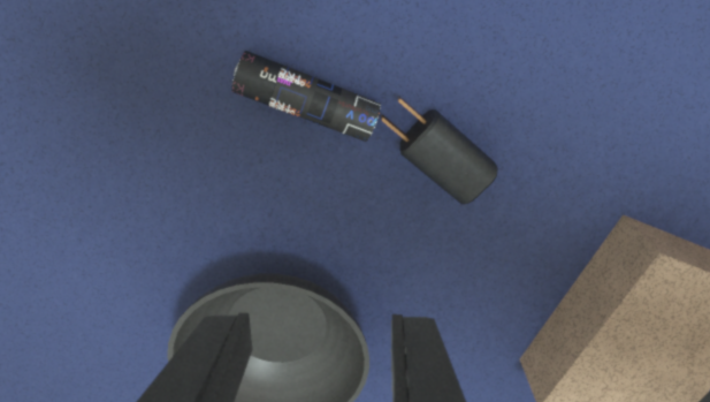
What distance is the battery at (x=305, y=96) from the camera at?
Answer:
About 0.247m.
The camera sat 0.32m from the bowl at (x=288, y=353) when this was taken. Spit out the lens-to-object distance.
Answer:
0.32m.
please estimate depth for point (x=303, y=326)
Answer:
About 0.311m.
